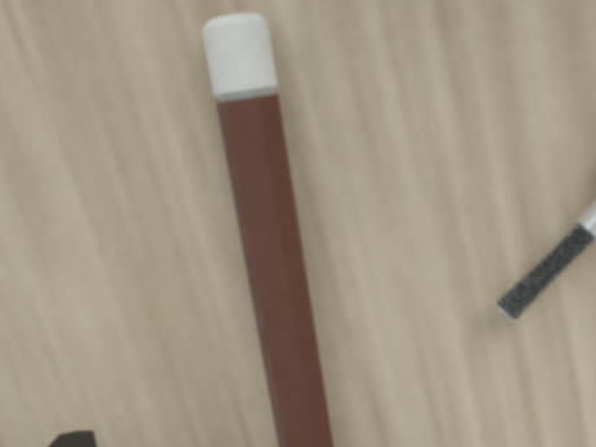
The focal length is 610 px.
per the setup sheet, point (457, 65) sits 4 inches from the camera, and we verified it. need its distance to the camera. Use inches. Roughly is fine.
It's 4 inches away.
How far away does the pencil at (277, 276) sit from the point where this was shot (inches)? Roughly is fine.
That's 4 inches.
